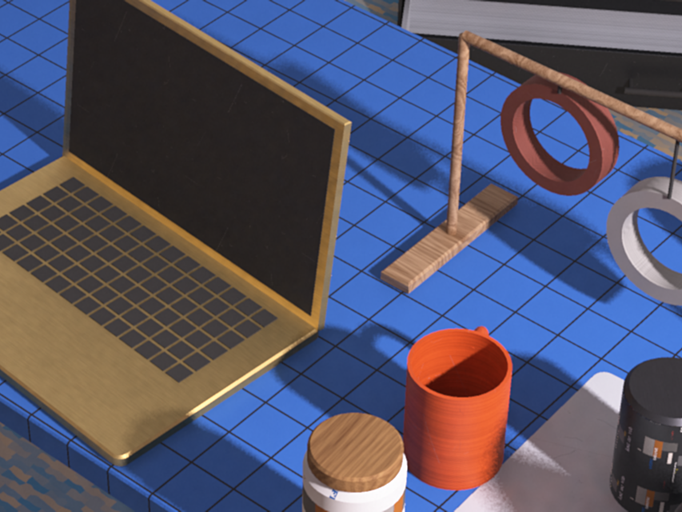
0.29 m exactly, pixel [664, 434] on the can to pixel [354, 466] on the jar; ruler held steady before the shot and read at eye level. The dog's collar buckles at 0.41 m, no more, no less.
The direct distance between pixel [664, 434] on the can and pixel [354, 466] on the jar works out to 0.29 m.
